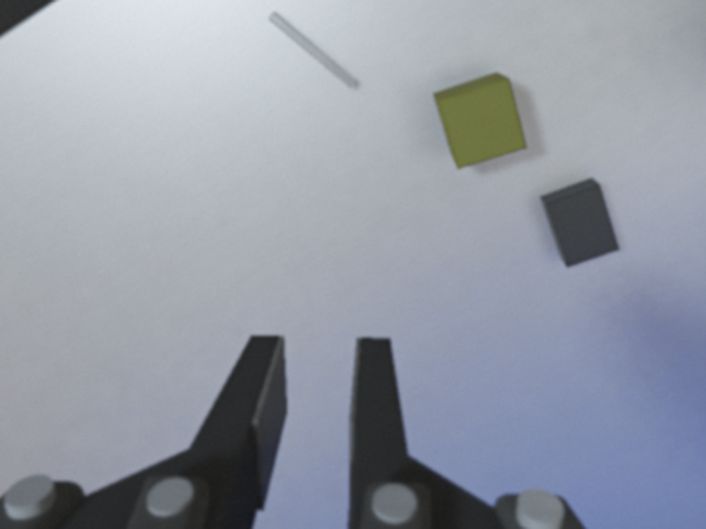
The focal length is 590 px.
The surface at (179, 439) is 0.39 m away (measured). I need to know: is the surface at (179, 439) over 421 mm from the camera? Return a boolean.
false
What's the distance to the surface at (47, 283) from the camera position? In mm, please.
350 mm
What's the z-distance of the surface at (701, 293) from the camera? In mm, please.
329 mm
